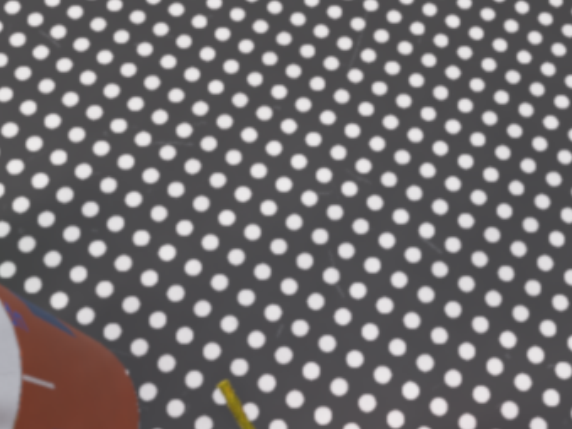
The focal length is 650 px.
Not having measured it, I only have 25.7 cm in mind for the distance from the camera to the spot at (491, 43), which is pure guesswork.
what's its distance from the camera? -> The spot at (491, 43) has a depth from the camera of 30.3 cm.
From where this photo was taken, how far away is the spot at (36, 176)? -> The camera depth at the spot at (36, 176) is 28.6 cm.
